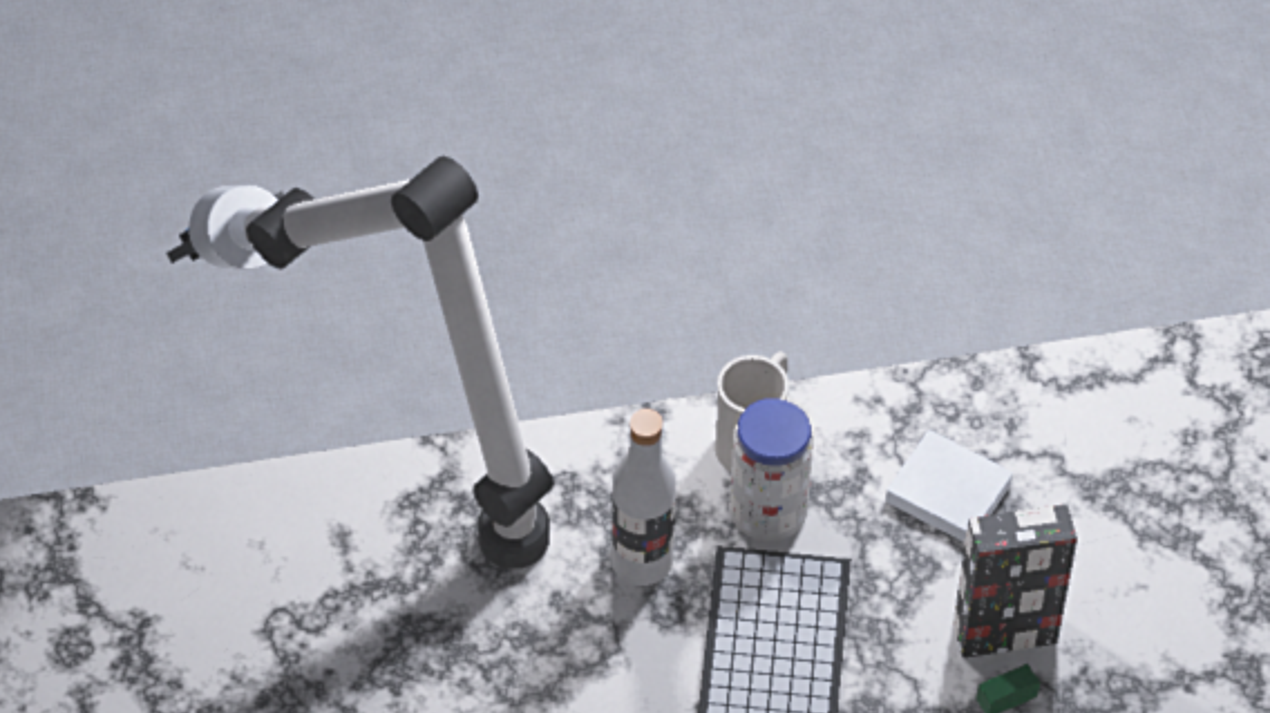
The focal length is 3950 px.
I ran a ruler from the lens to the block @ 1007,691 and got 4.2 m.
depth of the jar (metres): 4.24
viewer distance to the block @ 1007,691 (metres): 4.2
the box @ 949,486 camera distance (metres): 4.37
